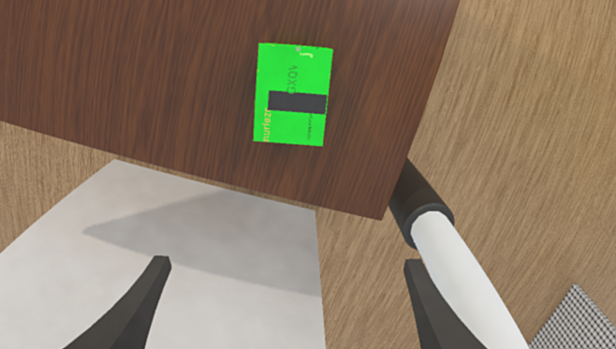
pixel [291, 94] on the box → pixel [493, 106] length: 104.9 cm
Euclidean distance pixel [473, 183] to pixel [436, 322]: 130.8 cm
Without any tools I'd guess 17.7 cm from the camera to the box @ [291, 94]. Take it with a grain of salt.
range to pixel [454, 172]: 121.6 cm
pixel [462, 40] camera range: 103 cm
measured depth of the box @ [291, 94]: 35.9 cm
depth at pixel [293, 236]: 106.2 cm
